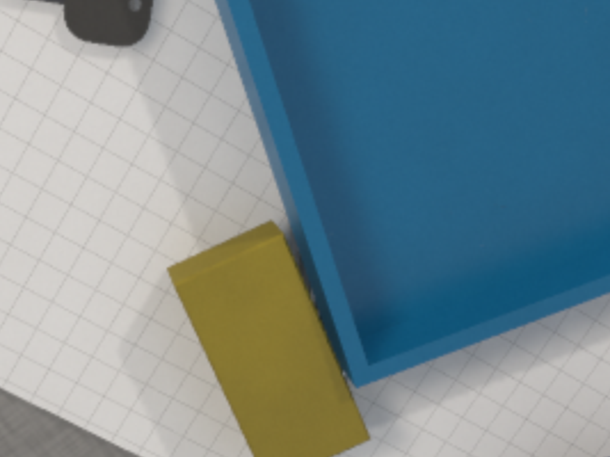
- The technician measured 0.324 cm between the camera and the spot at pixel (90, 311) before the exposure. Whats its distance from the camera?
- I think there's been a mix-up: it looks like 0.324 m, not 0.324 cm.
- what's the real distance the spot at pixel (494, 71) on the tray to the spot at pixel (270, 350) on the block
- About 0.112 m
